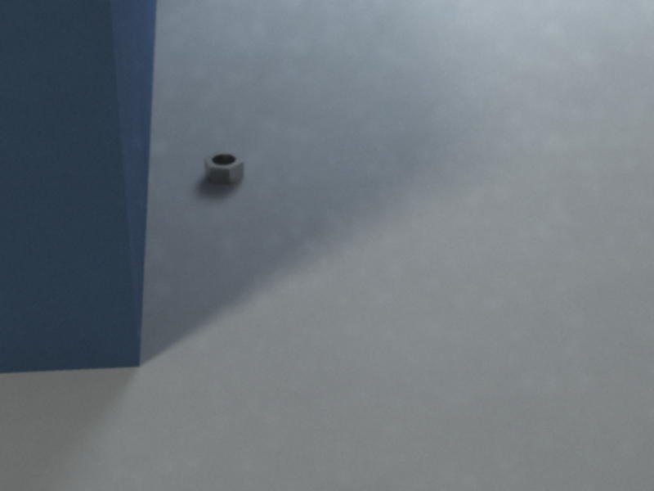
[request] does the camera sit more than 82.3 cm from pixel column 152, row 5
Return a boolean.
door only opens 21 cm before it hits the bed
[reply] False
